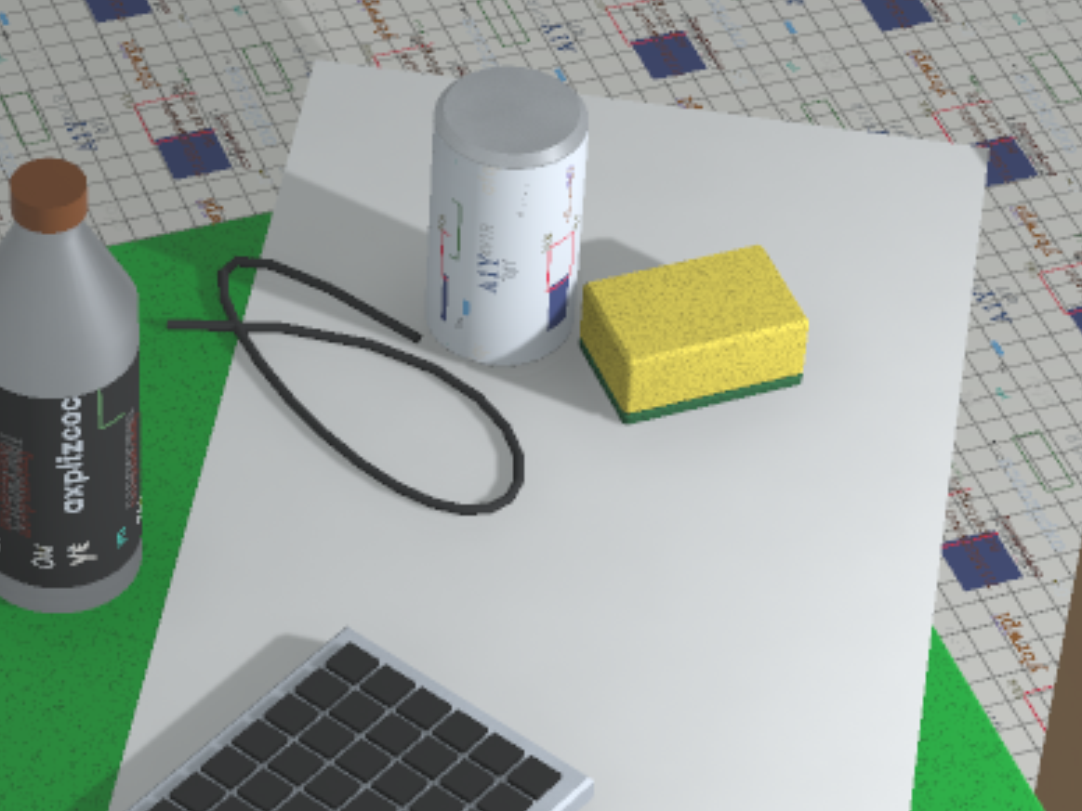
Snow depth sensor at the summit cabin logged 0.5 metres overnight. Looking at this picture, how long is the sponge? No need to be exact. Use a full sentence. The span of the sponge along its longest direction is 0.1 metres.
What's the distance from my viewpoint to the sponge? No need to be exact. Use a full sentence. Seen from the camera, the sponge lies at a depth of 2.1 metres.
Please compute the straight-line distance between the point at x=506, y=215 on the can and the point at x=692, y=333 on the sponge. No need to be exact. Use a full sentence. The straight-line distance between the point at x=506, y=215 on the can and the point at x=692, y=333 on the sponge is 0.1 metres.
